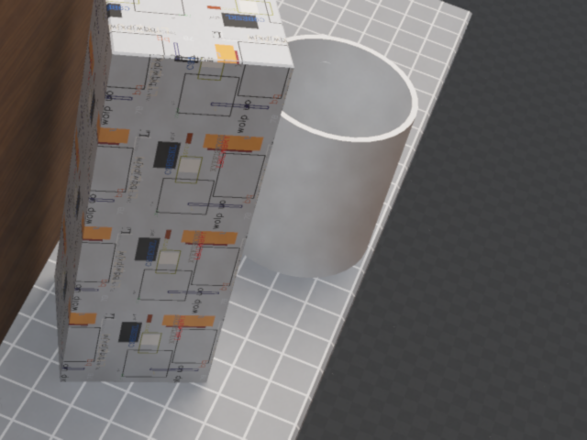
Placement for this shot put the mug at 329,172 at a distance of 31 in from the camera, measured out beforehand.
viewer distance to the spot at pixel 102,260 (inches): 27
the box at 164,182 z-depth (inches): 26
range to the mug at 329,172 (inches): 31
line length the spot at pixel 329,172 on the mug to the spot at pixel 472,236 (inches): 62
